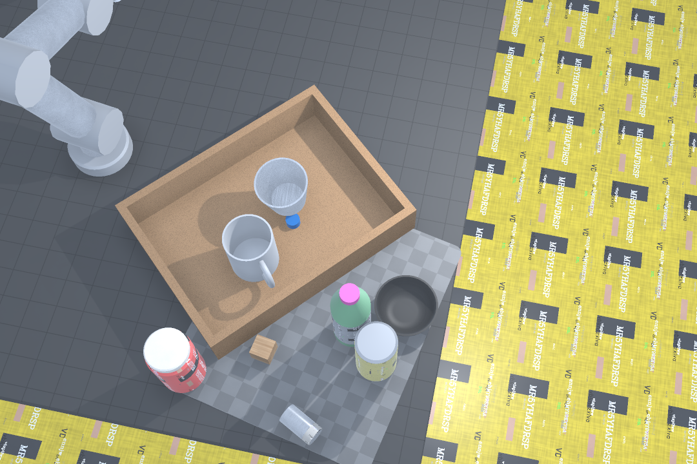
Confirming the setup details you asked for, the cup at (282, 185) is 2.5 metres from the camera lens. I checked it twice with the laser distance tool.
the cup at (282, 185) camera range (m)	2.5
